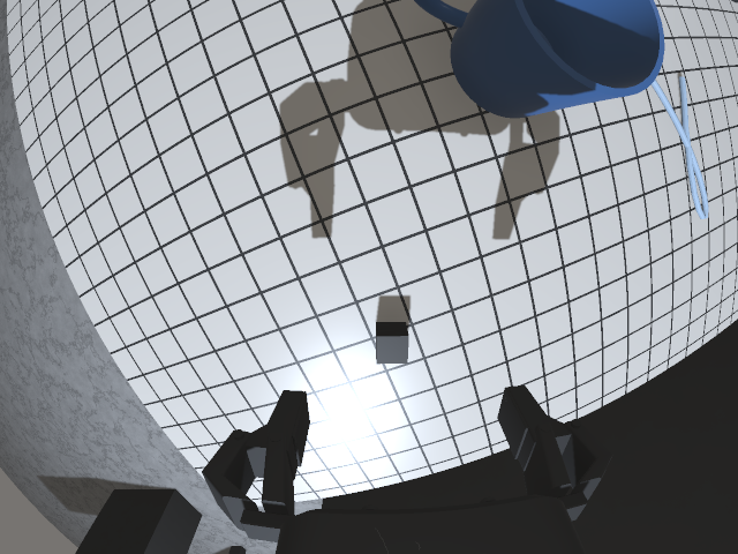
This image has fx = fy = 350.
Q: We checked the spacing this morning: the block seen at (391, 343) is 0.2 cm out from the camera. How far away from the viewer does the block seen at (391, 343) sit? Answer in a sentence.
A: That 0.2 cm doesn't fit this picture. I'd estimate 0.204 m.
